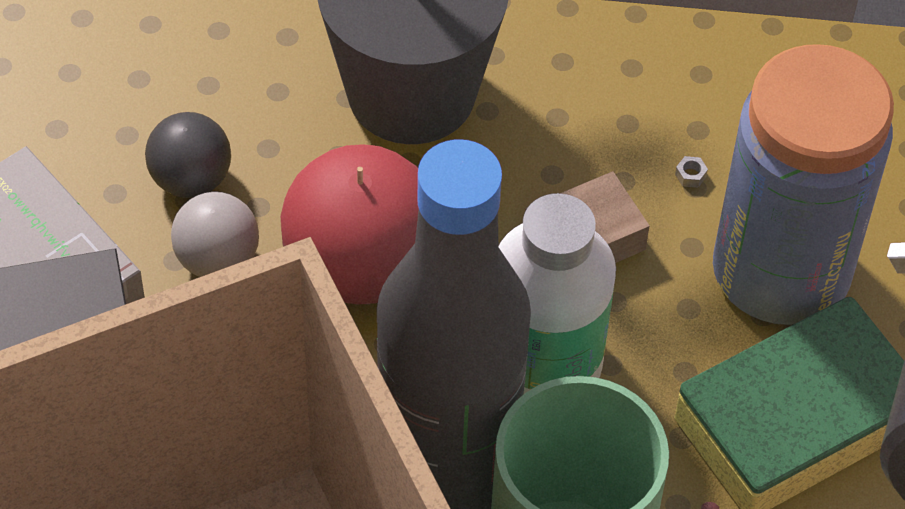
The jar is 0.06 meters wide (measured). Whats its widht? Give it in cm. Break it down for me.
Actual size ≈ 6.0 cm (your figure)
There's nothing to calculate: the width is 6.0 cm.
